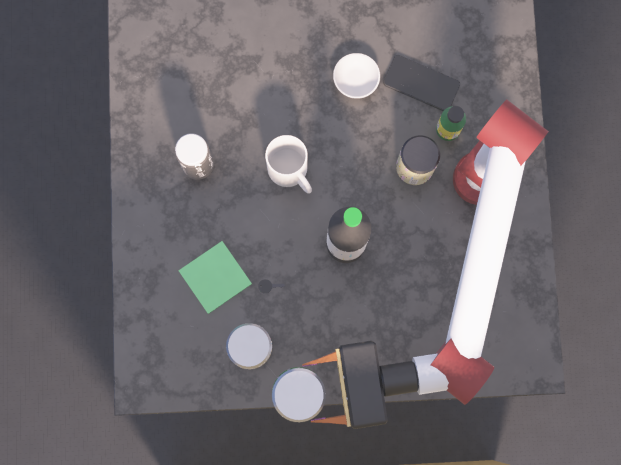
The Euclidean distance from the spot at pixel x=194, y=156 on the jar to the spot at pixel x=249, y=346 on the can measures 0.4m.
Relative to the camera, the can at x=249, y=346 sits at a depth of 2m.
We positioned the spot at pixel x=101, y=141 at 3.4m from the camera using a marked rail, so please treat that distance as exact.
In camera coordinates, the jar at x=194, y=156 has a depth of 2.2m.
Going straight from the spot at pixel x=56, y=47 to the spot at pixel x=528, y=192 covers 1.8m.
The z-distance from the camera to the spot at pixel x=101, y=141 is 3.4m.
